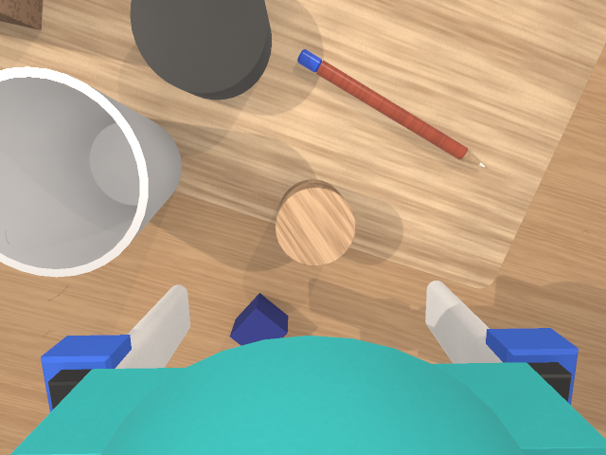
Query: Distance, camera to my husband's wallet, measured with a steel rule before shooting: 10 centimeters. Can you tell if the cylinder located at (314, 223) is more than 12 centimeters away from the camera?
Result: Yes
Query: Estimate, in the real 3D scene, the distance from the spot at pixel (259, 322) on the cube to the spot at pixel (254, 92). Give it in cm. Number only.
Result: 12
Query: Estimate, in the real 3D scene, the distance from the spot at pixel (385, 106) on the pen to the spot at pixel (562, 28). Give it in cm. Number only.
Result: 10
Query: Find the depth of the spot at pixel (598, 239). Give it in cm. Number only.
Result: 22
